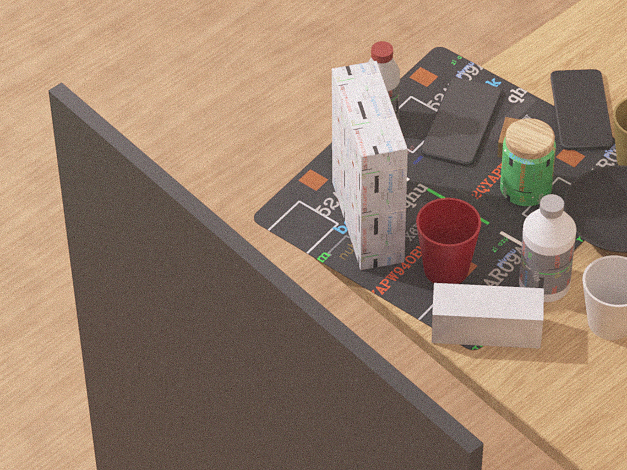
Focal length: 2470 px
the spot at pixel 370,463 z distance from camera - 9 ft
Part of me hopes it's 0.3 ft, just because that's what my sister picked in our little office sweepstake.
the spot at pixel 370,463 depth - 9 ft
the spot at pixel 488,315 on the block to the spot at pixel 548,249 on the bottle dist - 0.4 ft
